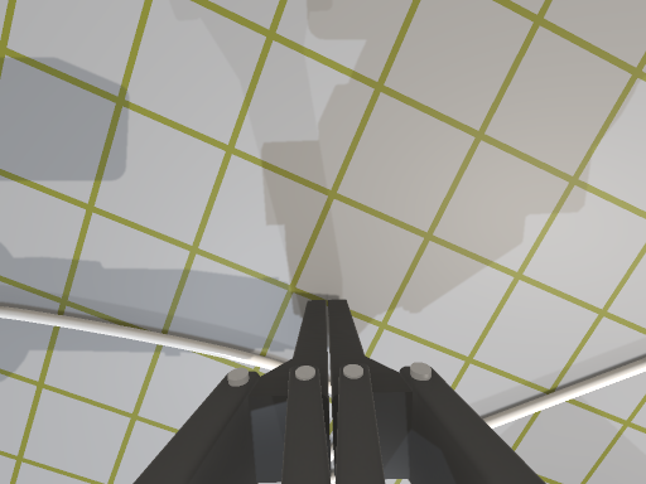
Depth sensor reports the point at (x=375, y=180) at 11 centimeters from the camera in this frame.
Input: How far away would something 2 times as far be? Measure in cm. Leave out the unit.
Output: 22
